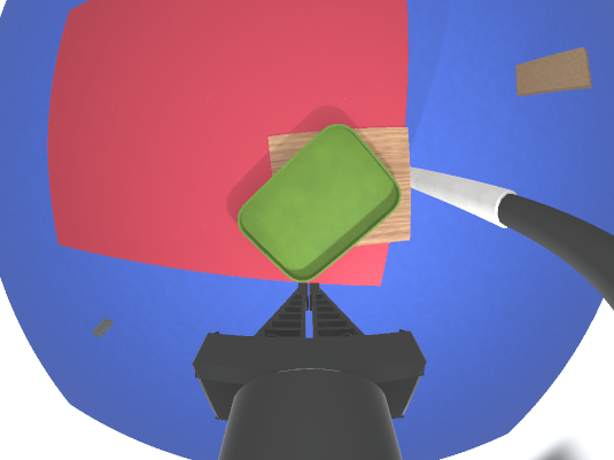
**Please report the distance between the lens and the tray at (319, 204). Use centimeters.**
The camera sees the tray at (319, 204) at a depth of 46.4 cm.

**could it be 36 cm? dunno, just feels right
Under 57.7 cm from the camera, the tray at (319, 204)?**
yes

